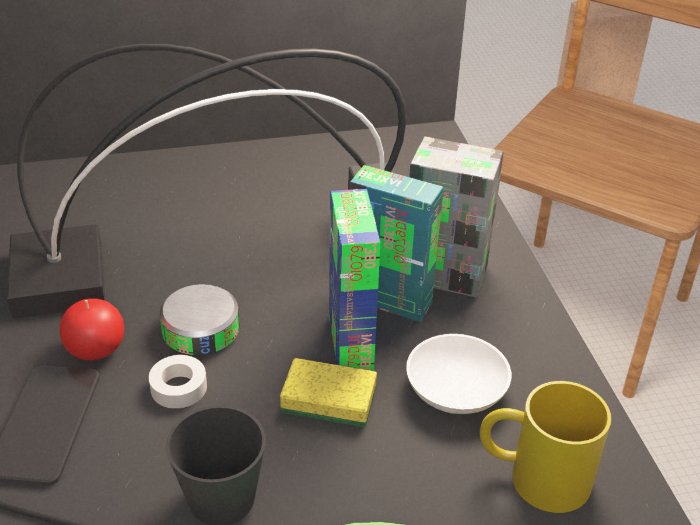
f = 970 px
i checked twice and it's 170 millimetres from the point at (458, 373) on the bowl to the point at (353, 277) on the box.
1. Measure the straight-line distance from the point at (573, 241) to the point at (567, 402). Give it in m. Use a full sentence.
Measured point to point, the point at (573, 241) and the point at (567, 402) are 1.668 metres apart.
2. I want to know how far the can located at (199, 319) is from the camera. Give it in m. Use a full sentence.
The can located at (199, 319) is at a depth of 1.024 metres.
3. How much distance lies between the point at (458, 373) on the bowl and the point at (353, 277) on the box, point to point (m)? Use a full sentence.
The 3D distance between the point at (458, 373) on the bowl and the point at (353, 277) on the box comes to 0.17 metres.
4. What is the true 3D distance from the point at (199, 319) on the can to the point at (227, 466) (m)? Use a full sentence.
The Euclidean distance from the point at (199, 319) on the can to the point at (227, 466) measures 0.183 metres.
